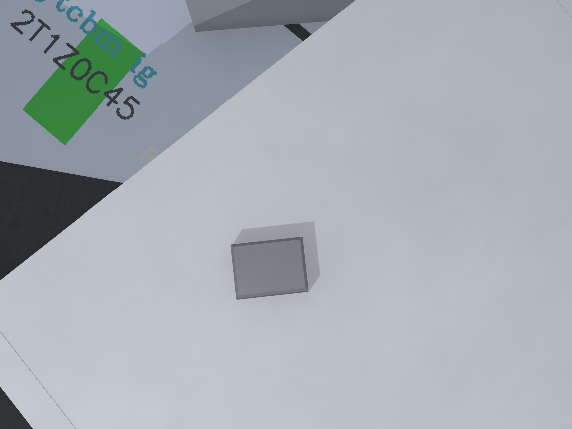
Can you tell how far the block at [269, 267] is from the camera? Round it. 0.77 meters.
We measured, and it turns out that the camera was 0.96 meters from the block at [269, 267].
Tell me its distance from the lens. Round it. 0.96 meters.
